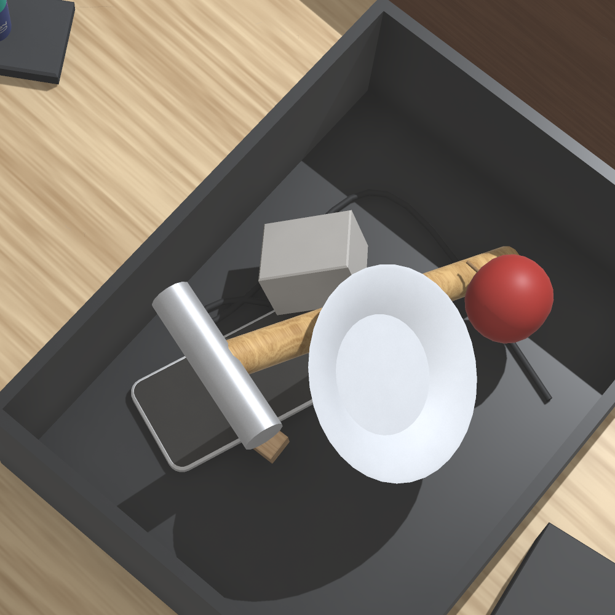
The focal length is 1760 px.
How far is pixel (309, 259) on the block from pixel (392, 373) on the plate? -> 104 mm
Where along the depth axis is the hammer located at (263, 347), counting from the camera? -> 1097 mm
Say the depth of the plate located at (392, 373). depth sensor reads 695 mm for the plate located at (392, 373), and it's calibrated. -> 695 mm
